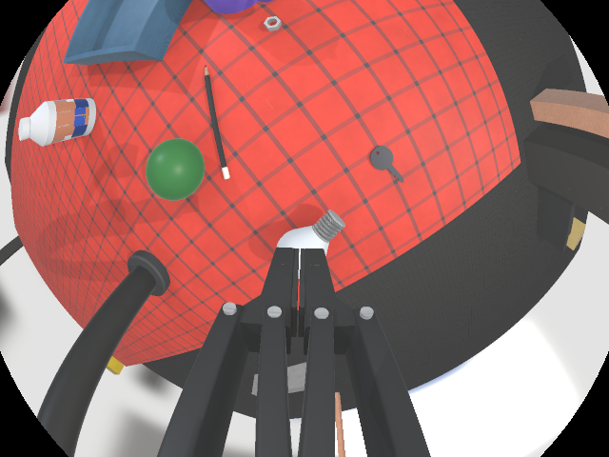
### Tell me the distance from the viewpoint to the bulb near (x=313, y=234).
Approx. 21.1 cm

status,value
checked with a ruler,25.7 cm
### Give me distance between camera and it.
25.7 cm

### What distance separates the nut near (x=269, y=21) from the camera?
Approx. 16.7 cm

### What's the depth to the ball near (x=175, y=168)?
Approx. 19.1 cm

